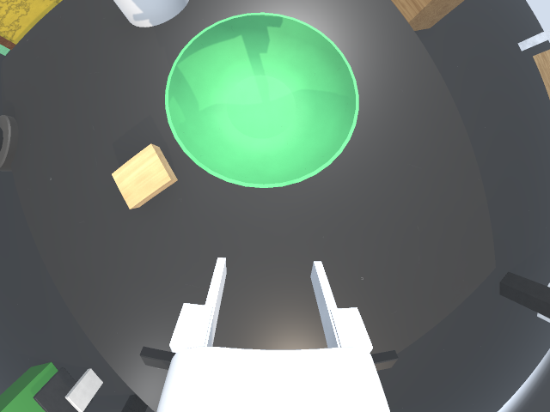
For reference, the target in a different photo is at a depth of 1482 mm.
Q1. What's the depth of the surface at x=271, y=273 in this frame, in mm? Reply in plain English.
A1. The z-distance from the camera to the surface at x=271, y=273 is 254 mm.

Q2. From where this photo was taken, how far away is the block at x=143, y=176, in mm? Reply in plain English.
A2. In camera coordinates, the block at x=143, y=176 has a depth of 211 mm.

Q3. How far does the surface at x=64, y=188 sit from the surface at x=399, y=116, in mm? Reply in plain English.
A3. The straight-line distance between the surface at x=399, y=116 and the surface at x=64, y=188 is 425 mm.

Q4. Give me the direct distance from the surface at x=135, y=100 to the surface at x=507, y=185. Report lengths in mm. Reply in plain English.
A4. Straight-line distance, the surface at x=135, y=100 to the surface at x=507, y=185: 1860 mm.

